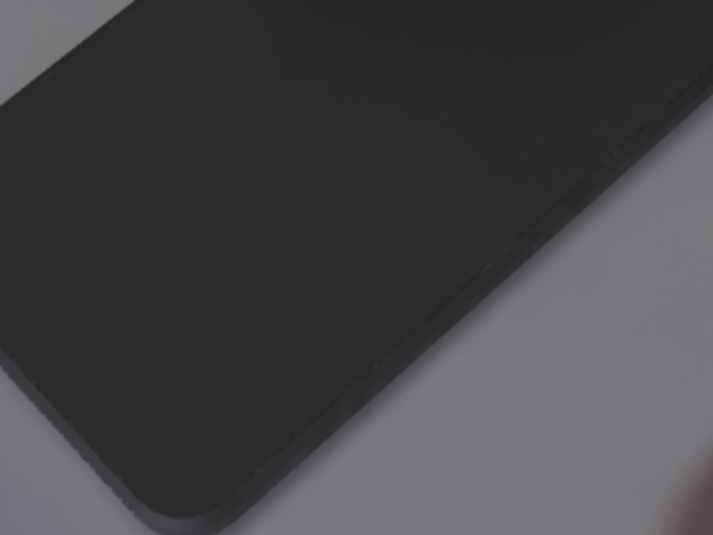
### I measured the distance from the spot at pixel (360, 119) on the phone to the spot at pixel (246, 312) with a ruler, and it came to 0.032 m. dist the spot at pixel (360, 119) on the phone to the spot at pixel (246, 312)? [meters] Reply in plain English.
0.032 m, going by the figure you gave.

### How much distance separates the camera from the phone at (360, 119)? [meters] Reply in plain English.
0.234 m.

